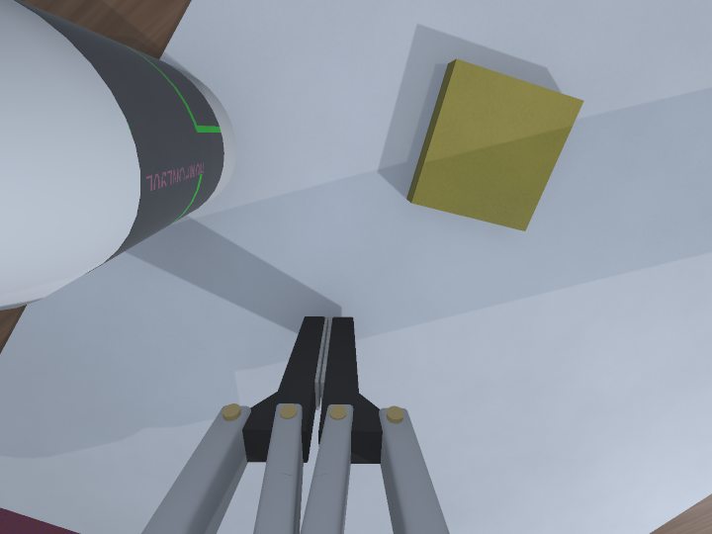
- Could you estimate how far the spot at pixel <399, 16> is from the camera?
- It's 10.3 cm away.
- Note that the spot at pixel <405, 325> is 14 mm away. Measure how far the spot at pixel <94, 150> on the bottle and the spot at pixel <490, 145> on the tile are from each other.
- roughly 10.7 cm
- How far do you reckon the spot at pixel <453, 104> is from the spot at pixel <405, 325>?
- 8.7 cm or so.
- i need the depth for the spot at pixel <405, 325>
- That 14 mm doesn't fit this picture. I'd estimate 14.5 cm.
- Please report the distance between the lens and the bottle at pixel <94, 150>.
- That's 4.5 cm.
